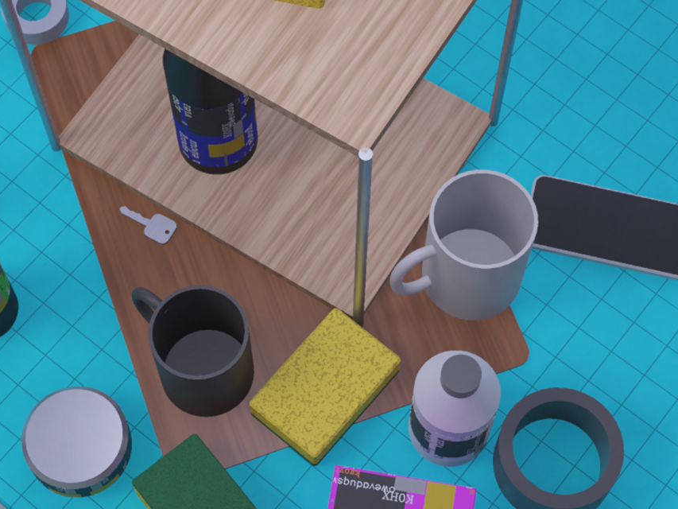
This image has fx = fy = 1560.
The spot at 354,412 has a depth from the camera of 1.25 m.
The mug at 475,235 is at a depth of 1.34 m.
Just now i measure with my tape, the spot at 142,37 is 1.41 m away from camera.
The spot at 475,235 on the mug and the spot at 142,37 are 0.35 m apart.
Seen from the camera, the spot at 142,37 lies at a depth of 1.41 m.
